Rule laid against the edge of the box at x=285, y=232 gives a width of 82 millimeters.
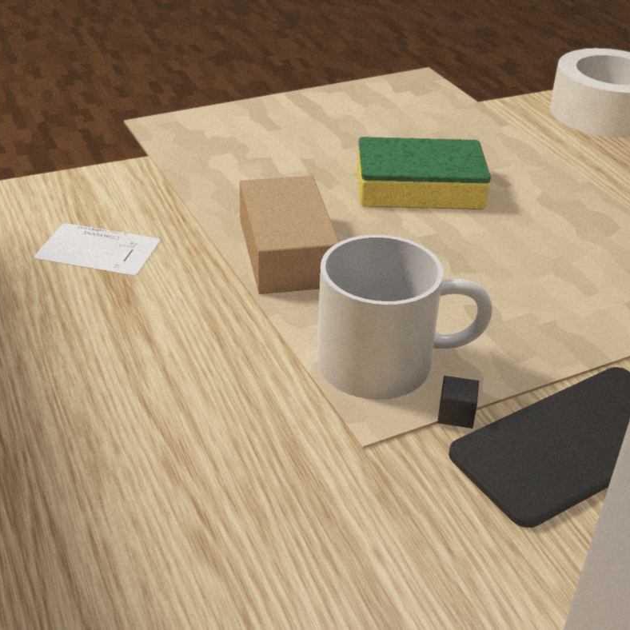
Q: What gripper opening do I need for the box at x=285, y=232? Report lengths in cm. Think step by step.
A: Actual size ≈ 8.2 cm (your figure)
So the width is 8.2 cm.
